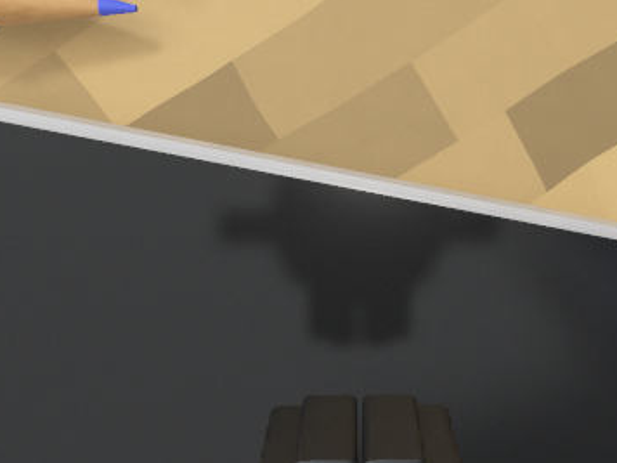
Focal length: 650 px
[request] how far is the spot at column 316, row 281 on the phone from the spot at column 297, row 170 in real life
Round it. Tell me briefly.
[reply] approx 2 cm
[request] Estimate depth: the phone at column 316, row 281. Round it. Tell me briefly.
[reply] The phone at column 316, row 281 sits about 12 cm away.
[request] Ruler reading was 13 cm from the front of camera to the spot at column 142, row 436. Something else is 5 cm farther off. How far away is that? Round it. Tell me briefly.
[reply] It works out to 18 cm.
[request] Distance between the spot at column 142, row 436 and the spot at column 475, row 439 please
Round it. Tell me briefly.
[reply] I get 7 cm.
